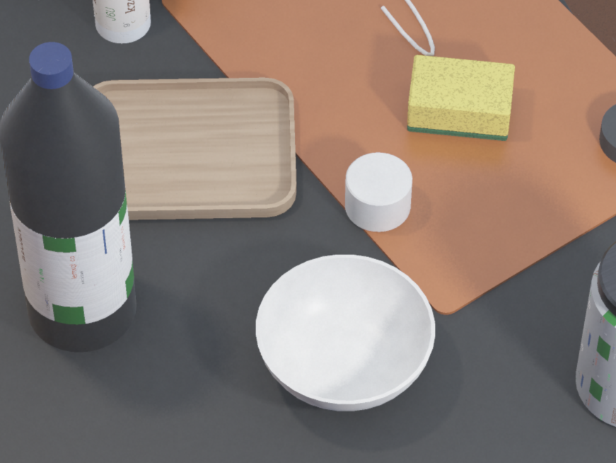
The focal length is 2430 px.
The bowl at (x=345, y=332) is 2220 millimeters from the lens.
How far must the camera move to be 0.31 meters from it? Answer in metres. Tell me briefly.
Going by the figure you gave, it's 1.91 meters.
